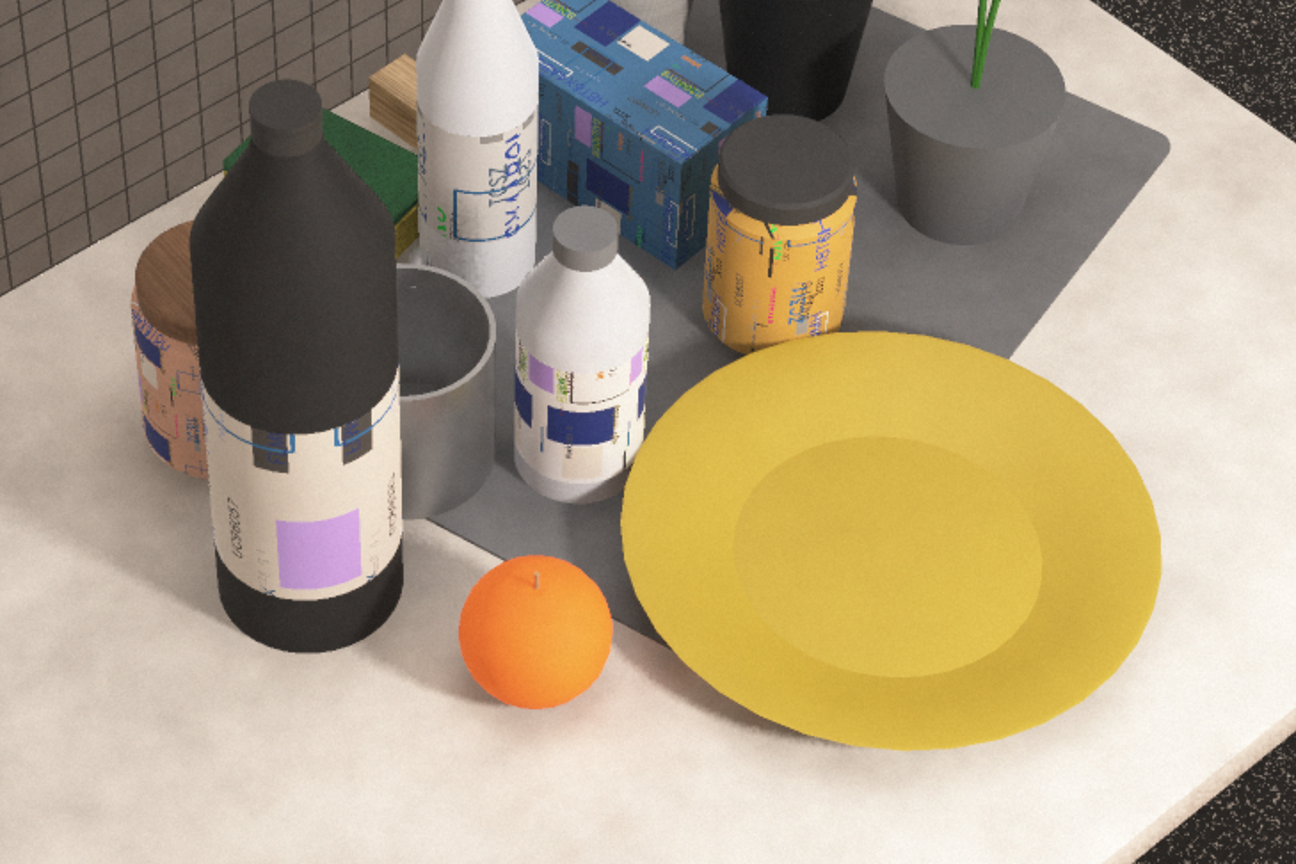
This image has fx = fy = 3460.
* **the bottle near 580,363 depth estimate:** 5.3 ft
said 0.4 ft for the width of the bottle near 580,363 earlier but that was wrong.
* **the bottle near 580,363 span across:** 0.2 ft
